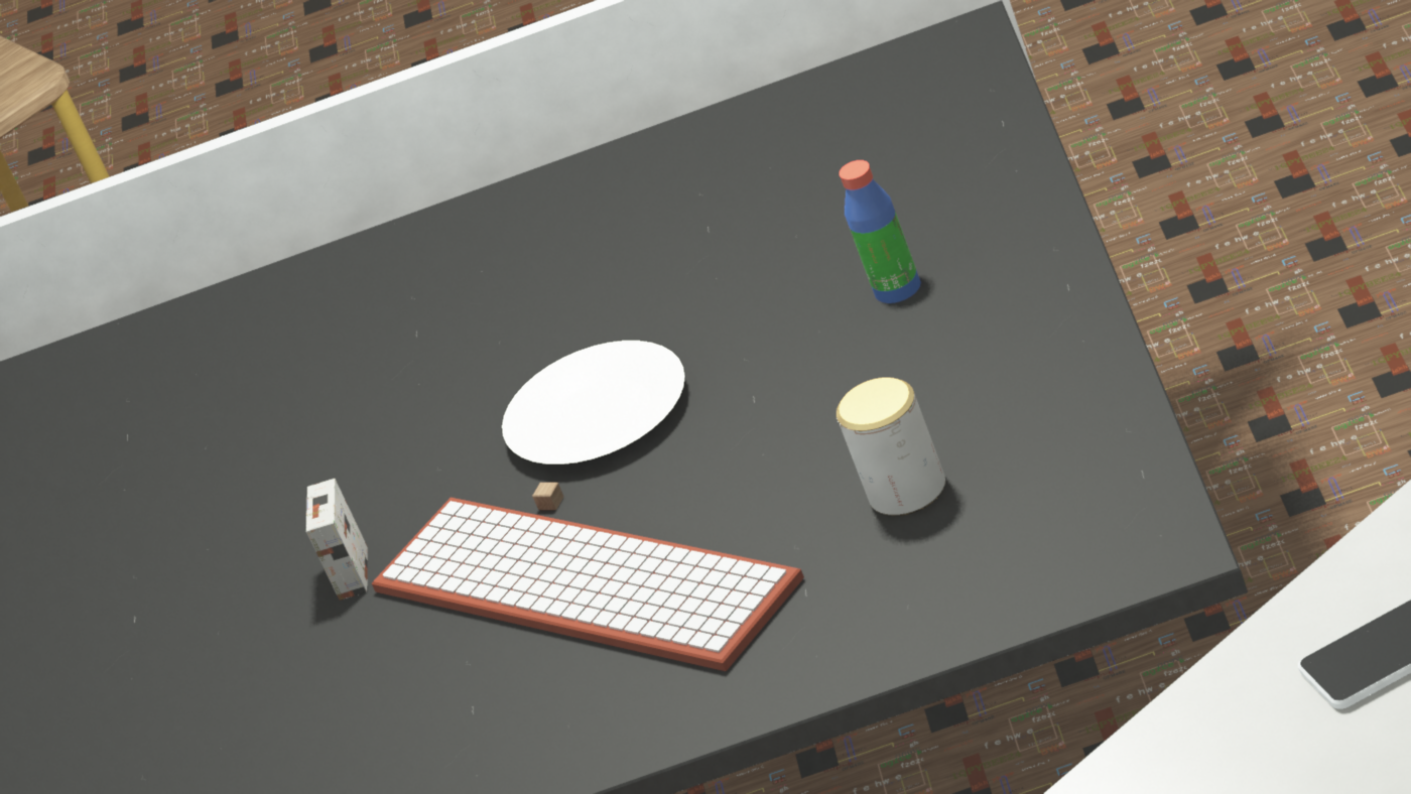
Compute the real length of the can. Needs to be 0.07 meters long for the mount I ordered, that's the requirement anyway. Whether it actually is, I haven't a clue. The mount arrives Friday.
0.13 meters.

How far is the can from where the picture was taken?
3.81 meters.

